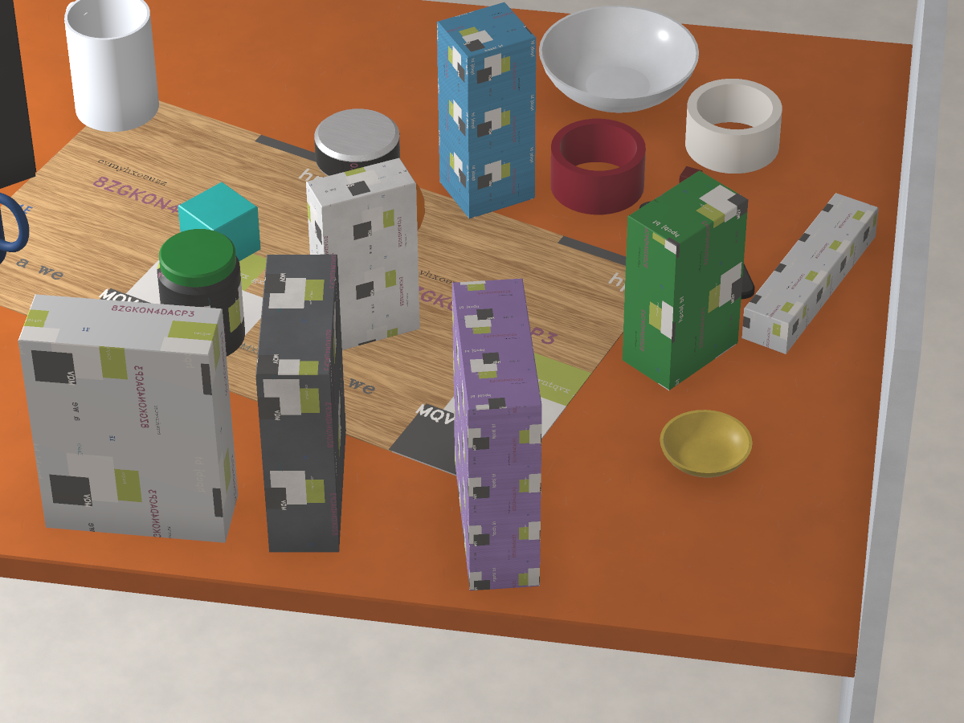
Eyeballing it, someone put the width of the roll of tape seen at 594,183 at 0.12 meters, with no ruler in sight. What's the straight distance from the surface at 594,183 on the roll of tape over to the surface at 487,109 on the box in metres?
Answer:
Approximately 0.14 m
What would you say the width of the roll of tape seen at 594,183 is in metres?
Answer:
Approximately 0.09 m
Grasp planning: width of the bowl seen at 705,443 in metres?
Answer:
Approximately 0.08 m
